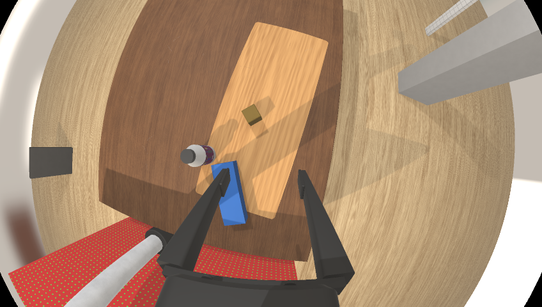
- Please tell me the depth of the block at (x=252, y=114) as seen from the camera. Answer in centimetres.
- About 40.8 cm.
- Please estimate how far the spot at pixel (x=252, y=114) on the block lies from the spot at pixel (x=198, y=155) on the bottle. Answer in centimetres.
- About 14.9 cm.
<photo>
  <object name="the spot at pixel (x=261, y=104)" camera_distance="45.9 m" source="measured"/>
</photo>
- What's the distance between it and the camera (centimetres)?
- 45.9 m can't be right. It looks like about 45.9 cm.
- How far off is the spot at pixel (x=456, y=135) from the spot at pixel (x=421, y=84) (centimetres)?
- About 92.6 cm.
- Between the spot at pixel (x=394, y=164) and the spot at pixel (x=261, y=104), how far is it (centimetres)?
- About 123.3 cm.
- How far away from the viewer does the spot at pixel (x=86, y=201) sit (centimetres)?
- About 123.4 cm.
